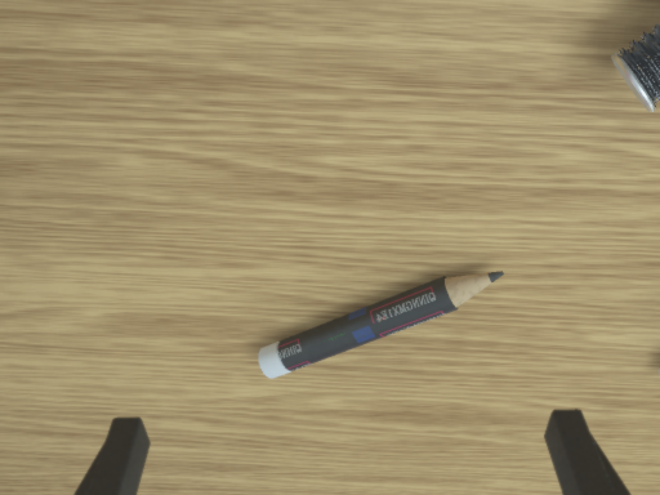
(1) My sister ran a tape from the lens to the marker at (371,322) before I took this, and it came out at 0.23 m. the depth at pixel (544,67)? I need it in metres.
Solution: 0.176
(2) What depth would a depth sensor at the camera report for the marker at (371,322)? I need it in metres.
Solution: 0.23
